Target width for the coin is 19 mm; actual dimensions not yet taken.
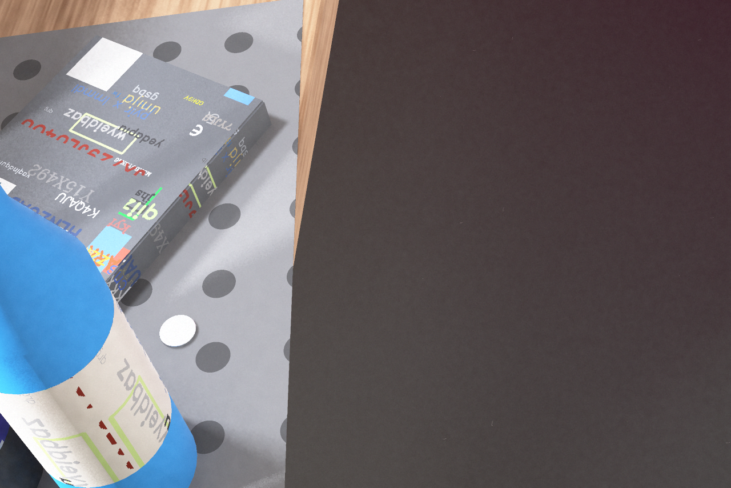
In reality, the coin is 18 mm wide.
